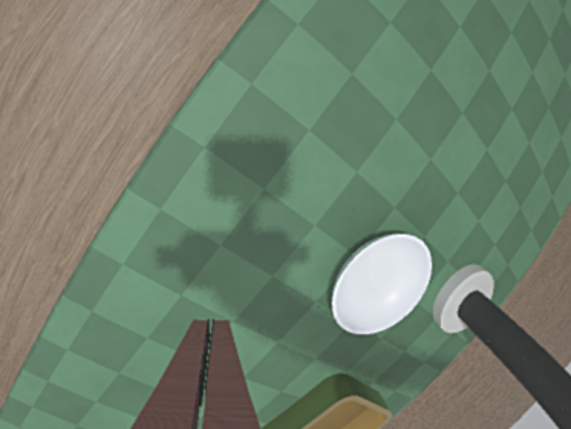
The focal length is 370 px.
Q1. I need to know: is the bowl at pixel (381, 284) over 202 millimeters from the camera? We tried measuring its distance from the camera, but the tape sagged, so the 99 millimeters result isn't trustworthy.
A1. yes

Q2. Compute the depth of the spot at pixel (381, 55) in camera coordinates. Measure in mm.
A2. 279 millimeters

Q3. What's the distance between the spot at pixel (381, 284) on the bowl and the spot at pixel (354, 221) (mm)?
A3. 83 millimeters

